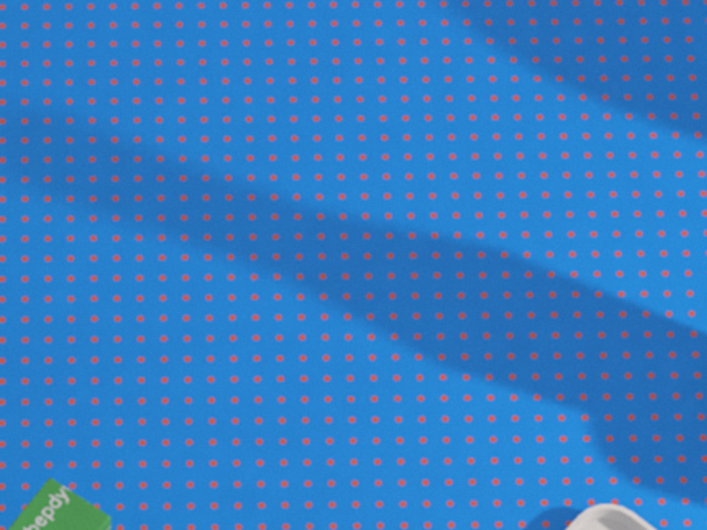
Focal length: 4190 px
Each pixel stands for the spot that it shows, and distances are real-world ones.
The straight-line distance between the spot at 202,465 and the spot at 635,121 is 0.33m.
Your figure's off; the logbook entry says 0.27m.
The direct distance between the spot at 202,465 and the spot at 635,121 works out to 0.27m.
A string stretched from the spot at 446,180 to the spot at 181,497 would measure 0.2m.
